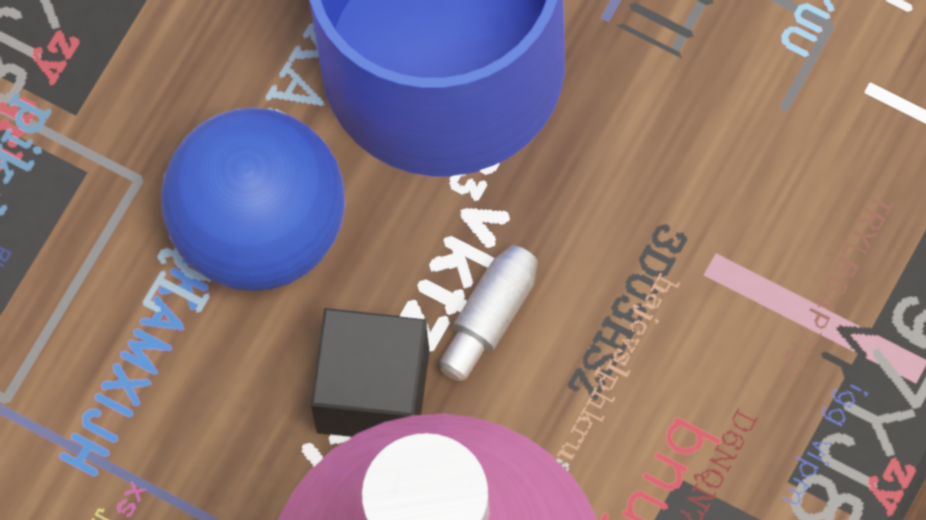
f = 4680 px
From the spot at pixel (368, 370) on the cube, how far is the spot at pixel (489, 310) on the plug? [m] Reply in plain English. The straight-line distance between the spot at pixel (368, 370) on the cube and the spot at pixel (489, 310) on the plug is 0.05 m.
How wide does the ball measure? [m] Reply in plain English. Measured across, the ball comes to 0.06 m.
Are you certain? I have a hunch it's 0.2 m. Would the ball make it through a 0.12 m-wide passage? yep
